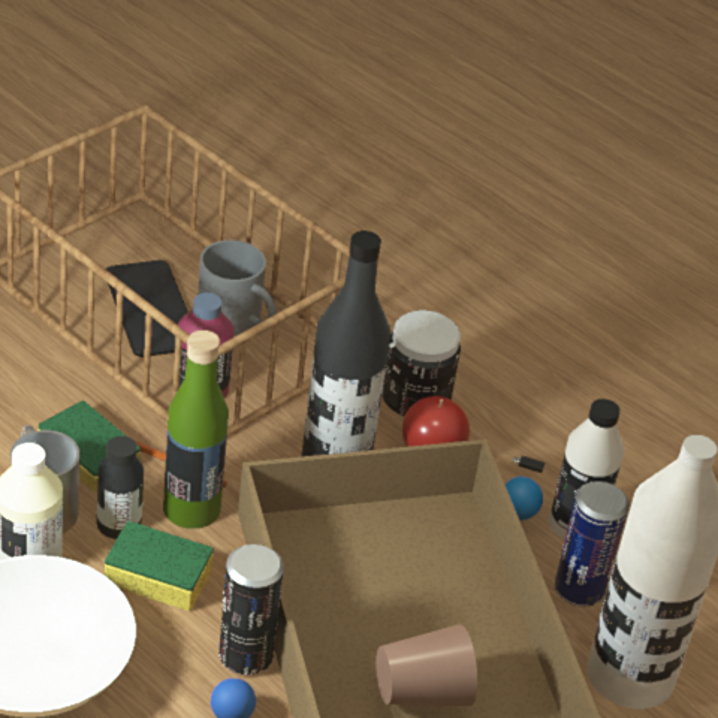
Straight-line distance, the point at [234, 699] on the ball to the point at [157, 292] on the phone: 0.6 m.
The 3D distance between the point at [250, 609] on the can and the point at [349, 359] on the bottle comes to 0.3 m.
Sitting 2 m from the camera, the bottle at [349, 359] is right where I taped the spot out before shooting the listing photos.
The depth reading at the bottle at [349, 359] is 2 m.
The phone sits 2.3 m from the camera.
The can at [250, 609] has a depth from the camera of 1.8 m.
